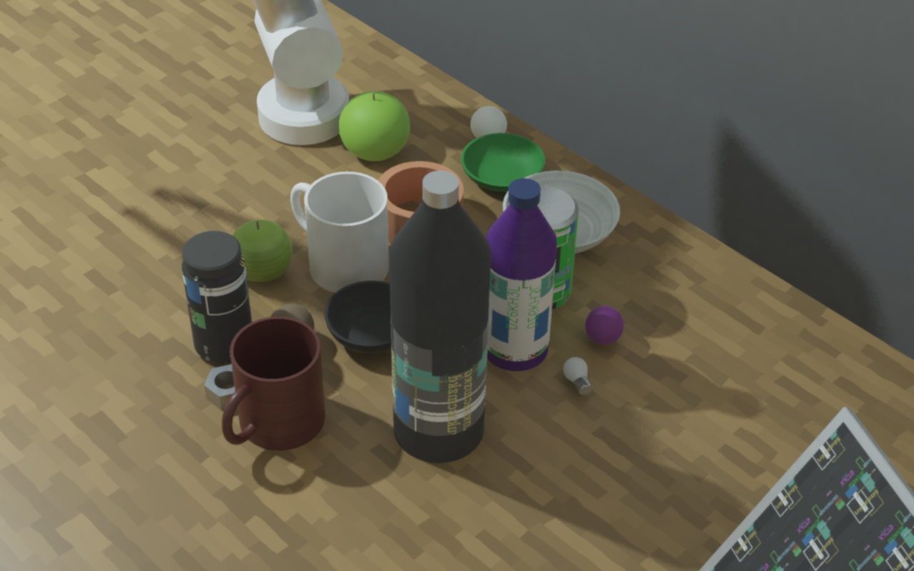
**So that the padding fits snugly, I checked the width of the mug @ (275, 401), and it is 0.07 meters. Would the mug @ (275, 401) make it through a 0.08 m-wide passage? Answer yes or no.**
yes

